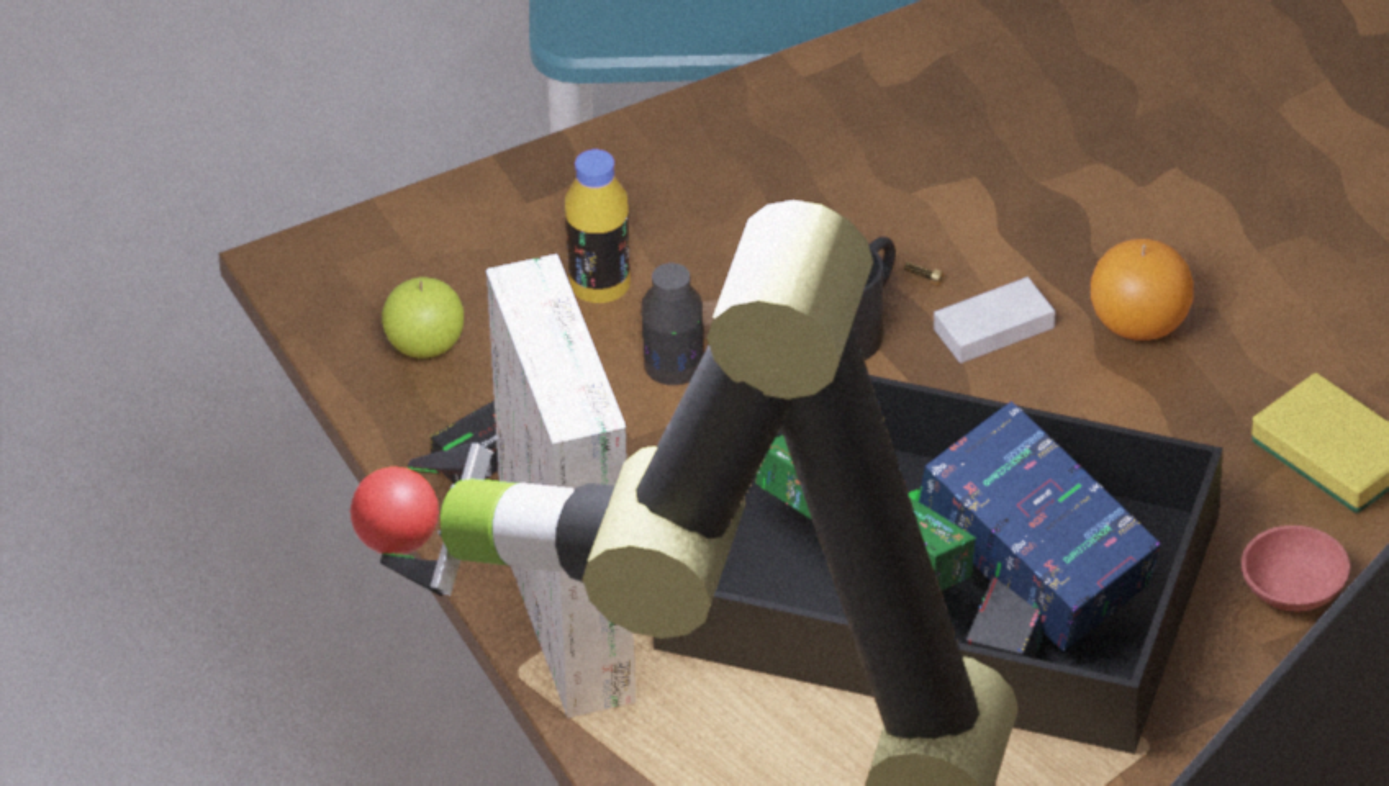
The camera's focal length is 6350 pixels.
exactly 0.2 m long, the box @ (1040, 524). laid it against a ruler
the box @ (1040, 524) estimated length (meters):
0.2
